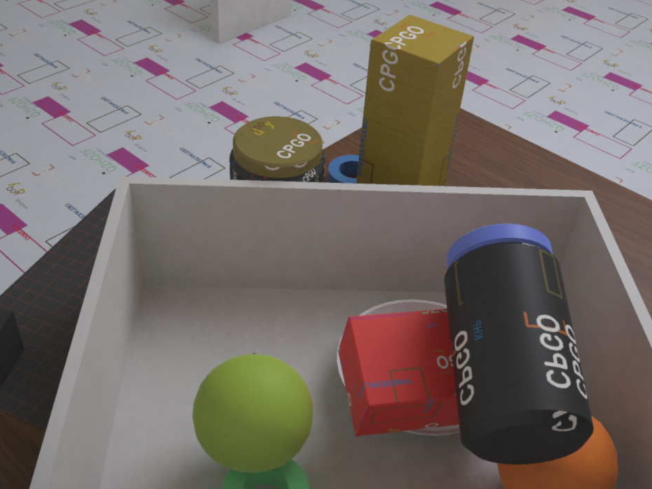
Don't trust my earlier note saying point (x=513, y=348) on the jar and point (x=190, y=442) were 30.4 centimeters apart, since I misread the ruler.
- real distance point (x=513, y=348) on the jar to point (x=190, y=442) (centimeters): 26.6
